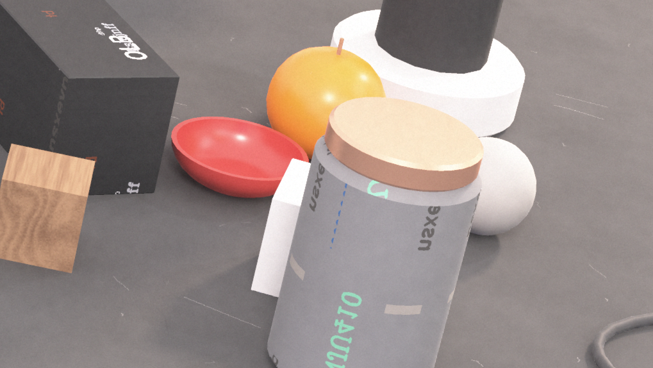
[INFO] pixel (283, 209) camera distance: 6 ft
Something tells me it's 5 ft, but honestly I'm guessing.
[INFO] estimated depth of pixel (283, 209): 6 ft
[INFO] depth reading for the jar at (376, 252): 5 ft
